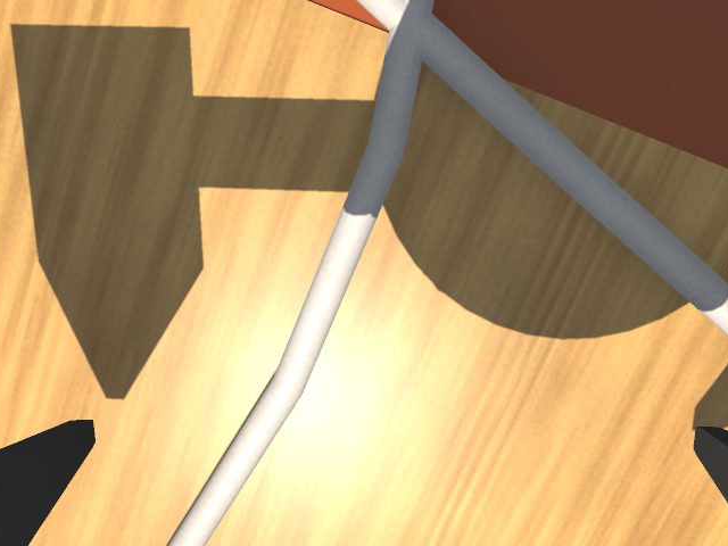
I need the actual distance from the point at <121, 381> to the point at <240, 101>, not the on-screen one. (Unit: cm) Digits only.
5.9
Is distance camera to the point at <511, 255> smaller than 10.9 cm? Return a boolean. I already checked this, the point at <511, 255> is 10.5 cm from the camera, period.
True.
